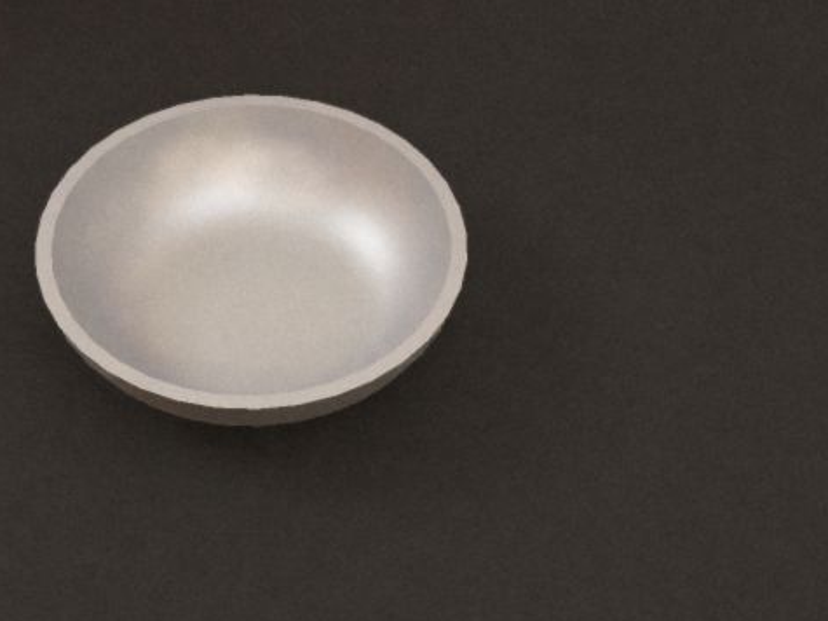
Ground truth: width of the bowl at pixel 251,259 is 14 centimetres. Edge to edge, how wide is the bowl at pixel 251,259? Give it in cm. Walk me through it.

Actual size ≈ 14.0 cm, as given
So the width is 14.0 cm.
